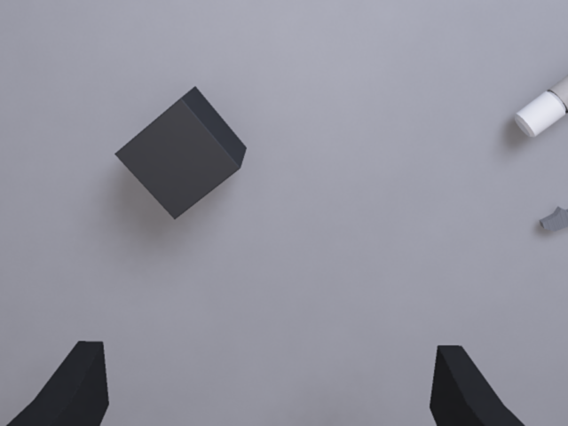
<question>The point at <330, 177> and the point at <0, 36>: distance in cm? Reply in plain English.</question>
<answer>11.2 centimetres</answer>
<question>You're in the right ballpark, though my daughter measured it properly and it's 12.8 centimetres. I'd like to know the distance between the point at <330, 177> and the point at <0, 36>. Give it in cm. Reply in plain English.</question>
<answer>It's 12.8 centimetres.</answer>
